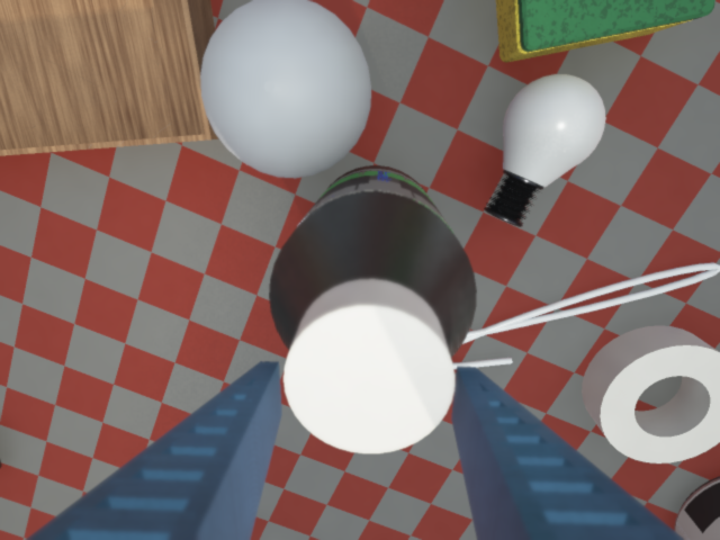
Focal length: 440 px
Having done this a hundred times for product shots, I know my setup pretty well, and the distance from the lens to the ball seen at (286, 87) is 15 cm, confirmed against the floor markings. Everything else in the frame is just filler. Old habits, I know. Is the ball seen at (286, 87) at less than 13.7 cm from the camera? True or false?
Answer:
False.
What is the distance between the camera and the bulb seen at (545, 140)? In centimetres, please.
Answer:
It's 18 cm away.
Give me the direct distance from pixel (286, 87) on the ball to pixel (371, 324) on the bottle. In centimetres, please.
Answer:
I get 9.9 cm.
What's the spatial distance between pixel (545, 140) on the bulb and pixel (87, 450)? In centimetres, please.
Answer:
I get 32.8 cm.
